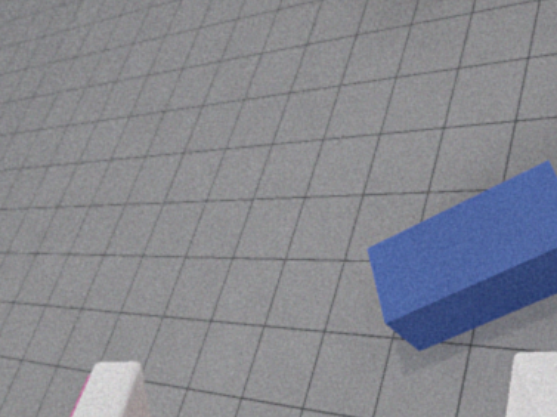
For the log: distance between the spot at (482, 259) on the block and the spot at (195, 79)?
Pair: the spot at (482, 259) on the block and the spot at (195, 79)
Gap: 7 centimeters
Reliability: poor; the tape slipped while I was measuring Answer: That's roughly 31.2 centimeters.
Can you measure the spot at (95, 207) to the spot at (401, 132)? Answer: About 24.4 centimeters apart.
